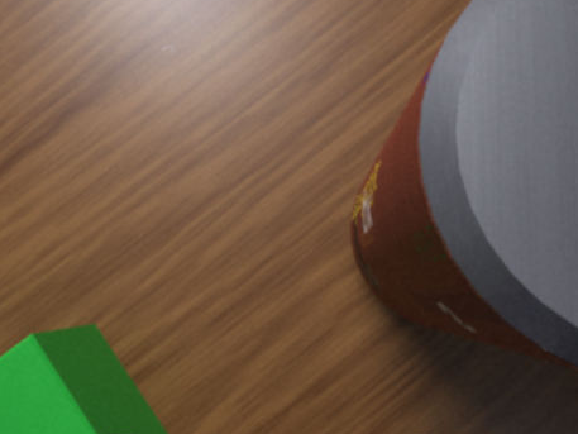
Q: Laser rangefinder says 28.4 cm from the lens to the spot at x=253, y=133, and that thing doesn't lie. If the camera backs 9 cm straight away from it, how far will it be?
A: 37.4 cm.
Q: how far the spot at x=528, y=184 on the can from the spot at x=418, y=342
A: 17.6 cm.
